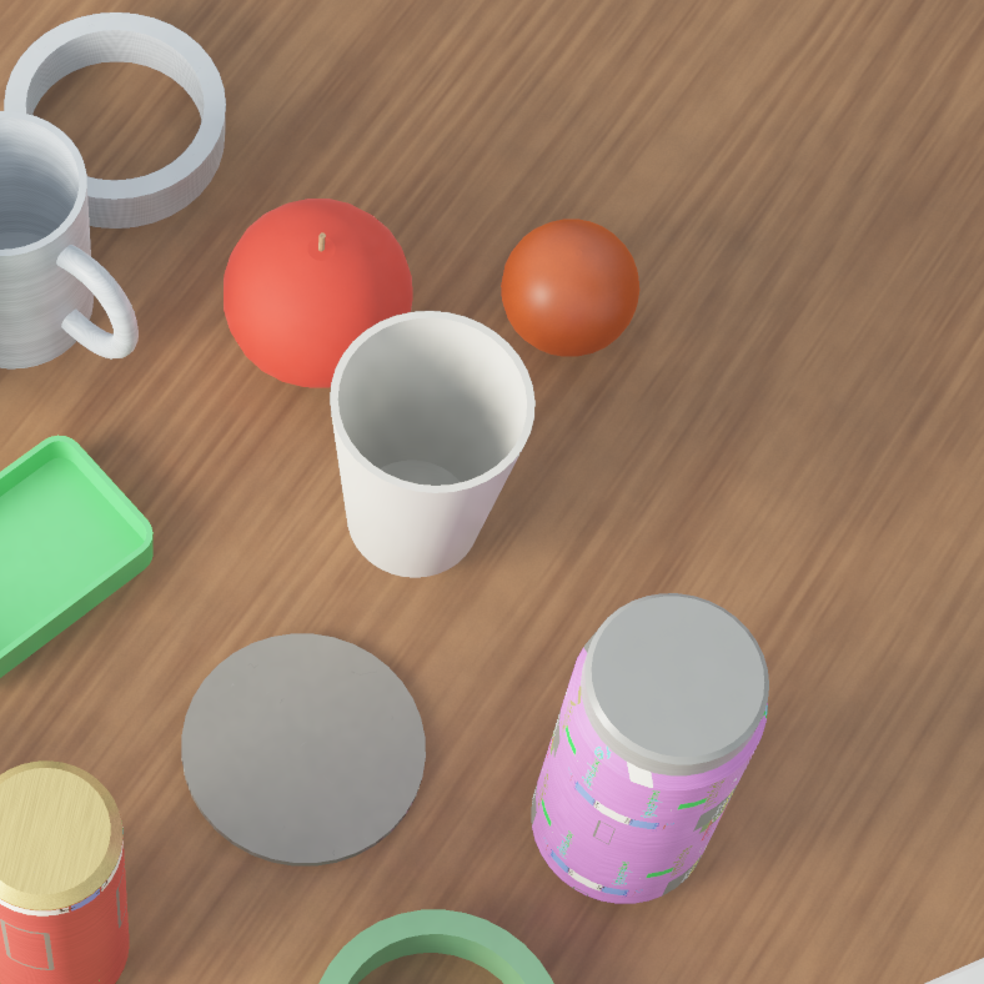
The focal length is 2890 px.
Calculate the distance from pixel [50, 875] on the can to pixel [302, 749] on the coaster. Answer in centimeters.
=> 18.4
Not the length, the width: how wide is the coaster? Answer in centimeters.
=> 9.5
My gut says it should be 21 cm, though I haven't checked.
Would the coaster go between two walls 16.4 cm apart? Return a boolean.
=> true
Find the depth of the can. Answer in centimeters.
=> 96.6
